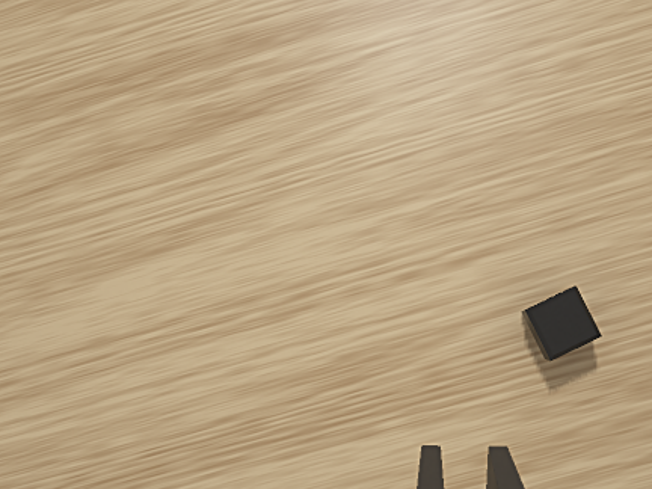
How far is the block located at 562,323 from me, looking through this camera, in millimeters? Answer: About 173 mm.
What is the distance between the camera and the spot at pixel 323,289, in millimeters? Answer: Looks like 209 mm.
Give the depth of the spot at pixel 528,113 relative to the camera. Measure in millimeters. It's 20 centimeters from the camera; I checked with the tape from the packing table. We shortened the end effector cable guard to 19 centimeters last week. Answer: You said it's 200 mm.
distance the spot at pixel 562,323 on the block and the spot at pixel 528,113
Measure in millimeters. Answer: It comes to 74 mm.
